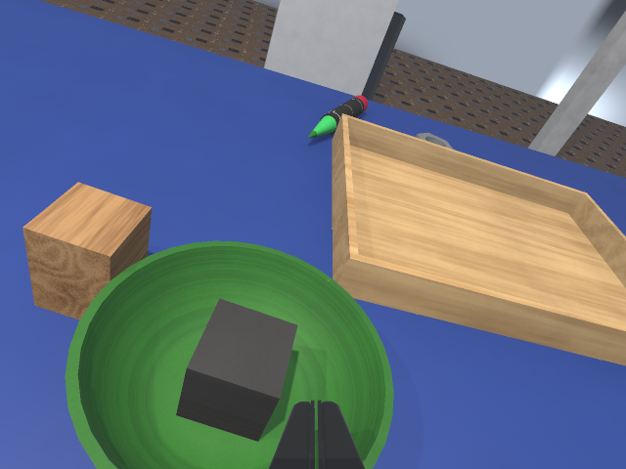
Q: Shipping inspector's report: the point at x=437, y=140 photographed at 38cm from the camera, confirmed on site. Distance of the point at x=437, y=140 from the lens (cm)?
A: 38
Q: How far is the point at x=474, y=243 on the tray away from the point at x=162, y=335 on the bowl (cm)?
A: 21
